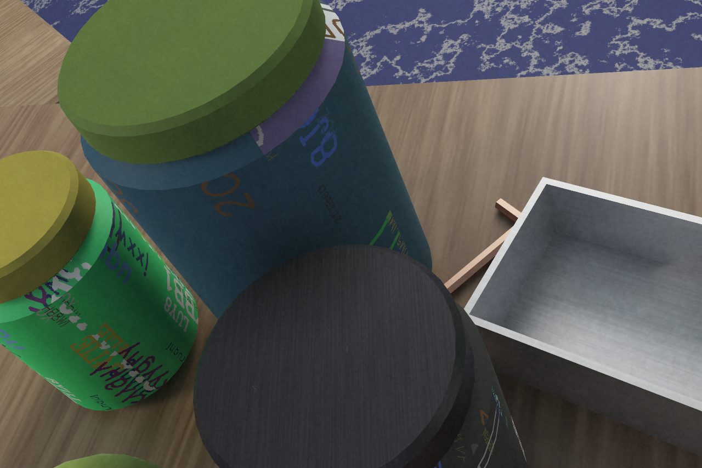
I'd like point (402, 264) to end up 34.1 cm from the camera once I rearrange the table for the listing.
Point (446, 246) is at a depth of 33 cm.
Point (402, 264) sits 21 cm from the camera.
